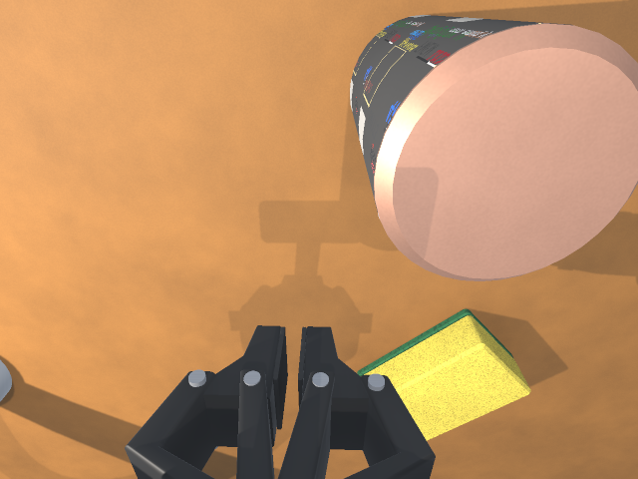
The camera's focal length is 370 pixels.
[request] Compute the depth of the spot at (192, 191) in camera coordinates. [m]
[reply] 0.226
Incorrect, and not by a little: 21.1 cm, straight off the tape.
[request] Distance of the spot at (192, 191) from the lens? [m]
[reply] 0.211
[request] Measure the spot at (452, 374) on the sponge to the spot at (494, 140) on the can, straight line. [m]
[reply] 0.2
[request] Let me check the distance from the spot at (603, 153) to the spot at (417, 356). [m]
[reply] 0.201
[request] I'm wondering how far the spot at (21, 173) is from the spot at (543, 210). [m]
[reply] 0.251
